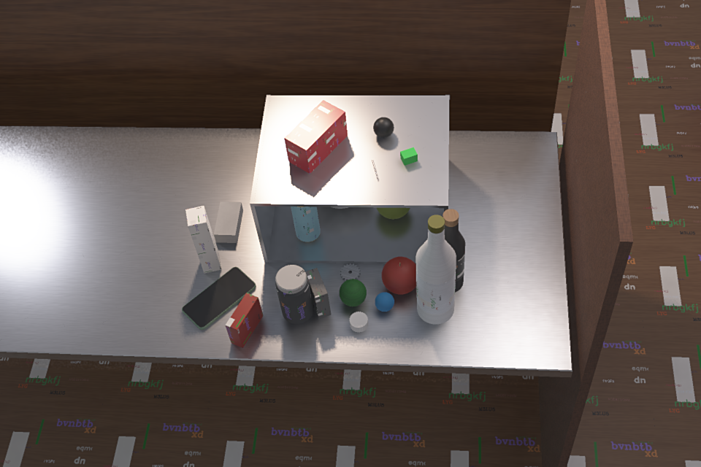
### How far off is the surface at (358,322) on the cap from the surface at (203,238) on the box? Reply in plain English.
Roughly 0.36 metres in a straight line.

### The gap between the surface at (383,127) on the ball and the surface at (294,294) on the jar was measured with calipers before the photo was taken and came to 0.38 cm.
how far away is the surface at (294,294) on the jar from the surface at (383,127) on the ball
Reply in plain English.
That 0.38 cm doesn't fit this picture. I'd estimate 0.38 metres.

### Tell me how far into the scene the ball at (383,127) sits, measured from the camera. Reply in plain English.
The ball at (383,127) sits about 1.95 metres away.

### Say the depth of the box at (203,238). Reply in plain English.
About 1.98 metres from the camera.

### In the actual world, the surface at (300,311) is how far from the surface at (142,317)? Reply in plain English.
That's roughly 0.34 metres.

